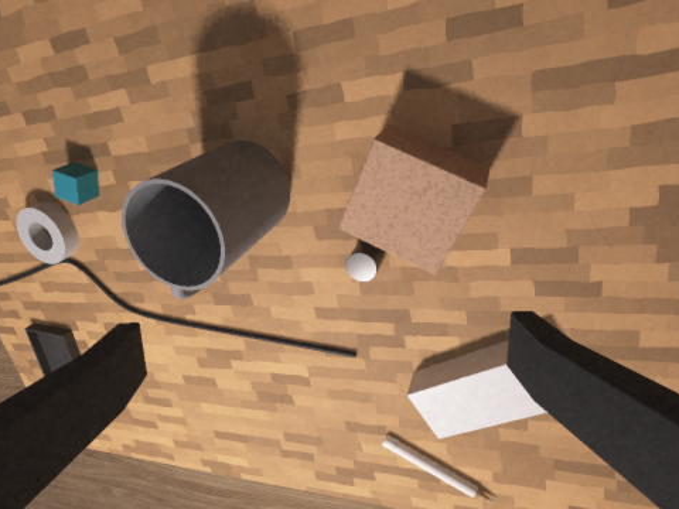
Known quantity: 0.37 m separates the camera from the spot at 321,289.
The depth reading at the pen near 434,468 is 0.403 m.
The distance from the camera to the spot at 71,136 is 0.382 m.
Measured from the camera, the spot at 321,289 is 0.37 m away.
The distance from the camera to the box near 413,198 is 0.276 m.
